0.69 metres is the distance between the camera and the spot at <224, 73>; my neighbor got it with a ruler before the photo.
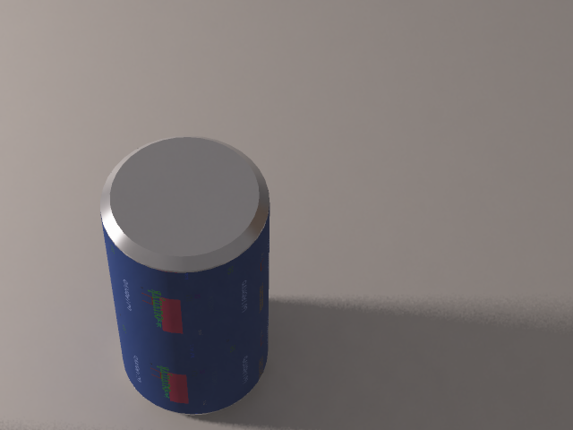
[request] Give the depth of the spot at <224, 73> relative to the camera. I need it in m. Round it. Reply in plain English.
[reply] You said it's 0.69 metres.
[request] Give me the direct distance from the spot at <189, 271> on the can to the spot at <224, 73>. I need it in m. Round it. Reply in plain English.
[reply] 0.22 metres
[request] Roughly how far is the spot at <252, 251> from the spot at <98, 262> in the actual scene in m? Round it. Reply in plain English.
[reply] 0.14 metres
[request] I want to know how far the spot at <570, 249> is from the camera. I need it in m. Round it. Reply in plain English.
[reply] The camera is 0.63 metres from the spot at <570, 249>.
